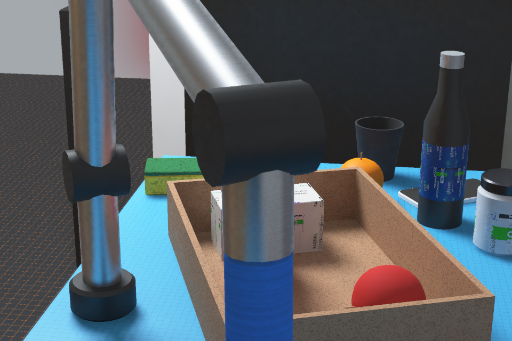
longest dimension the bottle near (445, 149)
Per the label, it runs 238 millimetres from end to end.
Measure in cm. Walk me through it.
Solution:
Physical span ≈ 23.8 cm, as given
There's nothing to calculate: the length is 23.8 cm.
